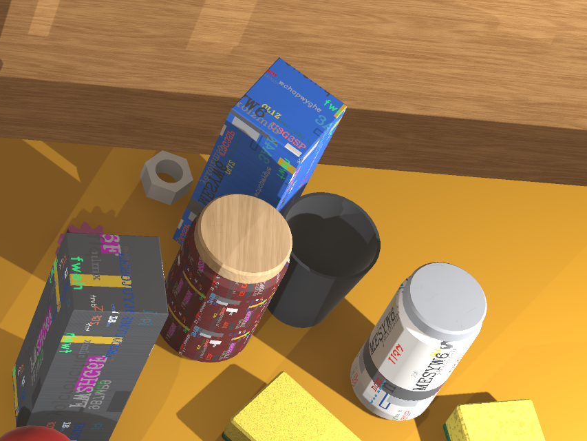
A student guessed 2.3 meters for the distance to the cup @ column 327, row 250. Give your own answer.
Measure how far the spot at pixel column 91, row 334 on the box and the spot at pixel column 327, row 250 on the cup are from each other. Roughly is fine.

0.3 meters

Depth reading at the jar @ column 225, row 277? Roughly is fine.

1.8 meters

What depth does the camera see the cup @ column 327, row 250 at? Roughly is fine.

1.9 meters

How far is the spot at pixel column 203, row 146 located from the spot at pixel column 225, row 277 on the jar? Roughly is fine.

0.5 meters

